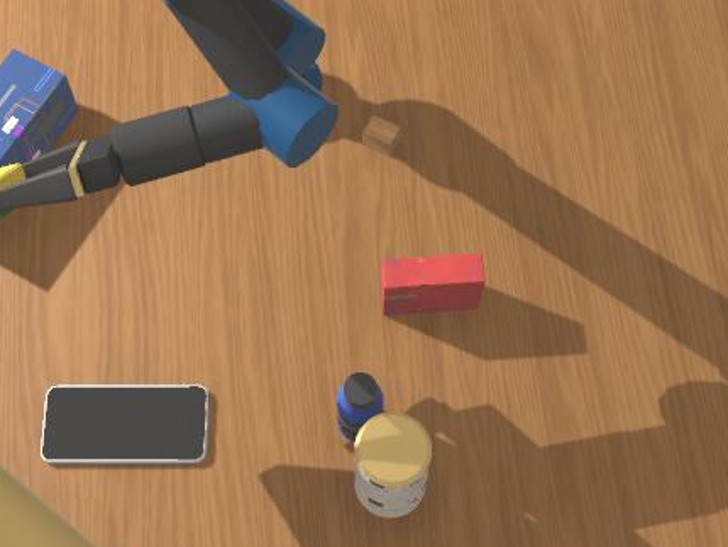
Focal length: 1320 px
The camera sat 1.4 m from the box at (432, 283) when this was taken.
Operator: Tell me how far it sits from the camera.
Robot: Based on your figure, 1.4 m.
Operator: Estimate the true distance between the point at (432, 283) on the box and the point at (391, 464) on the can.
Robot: 0.223 m
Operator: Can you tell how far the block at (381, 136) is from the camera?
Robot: 1.526 m from the camera.
